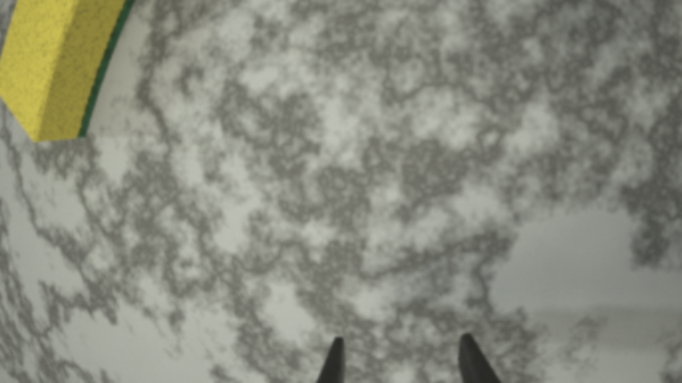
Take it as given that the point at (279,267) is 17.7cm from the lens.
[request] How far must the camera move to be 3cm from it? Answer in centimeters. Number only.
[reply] 14.7
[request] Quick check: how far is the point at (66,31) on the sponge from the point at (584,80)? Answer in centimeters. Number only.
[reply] 23.1
